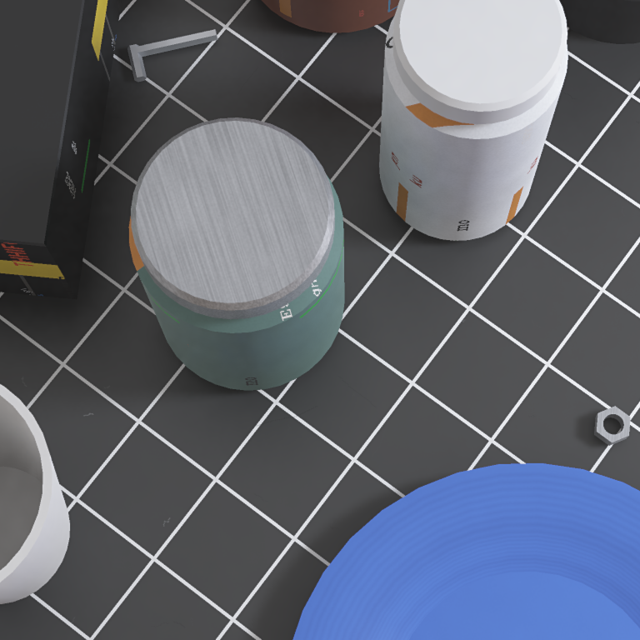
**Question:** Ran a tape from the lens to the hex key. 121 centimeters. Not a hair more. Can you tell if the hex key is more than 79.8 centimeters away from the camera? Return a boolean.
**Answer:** true

